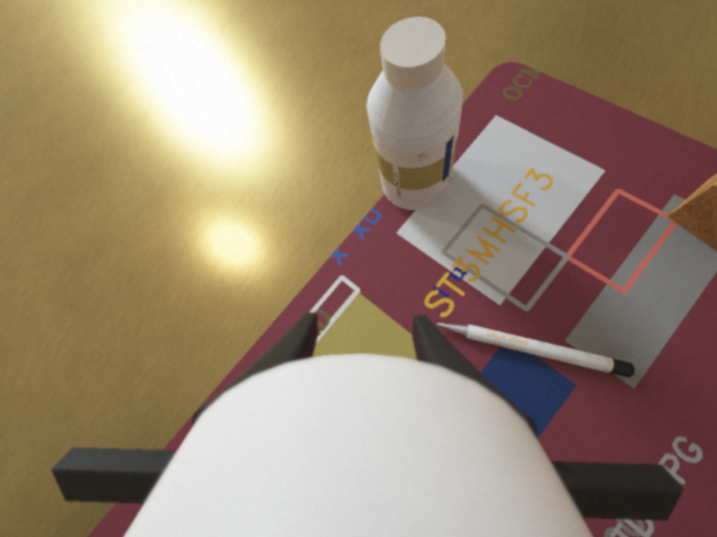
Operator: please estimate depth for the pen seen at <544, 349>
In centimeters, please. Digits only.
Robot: 20.7
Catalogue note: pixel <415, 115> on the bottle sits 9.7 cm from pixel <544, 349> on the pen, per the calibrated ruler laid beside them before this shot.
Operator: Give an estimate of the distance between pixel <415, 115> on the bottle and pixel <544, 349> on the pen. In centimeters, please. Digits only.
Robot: 9.7
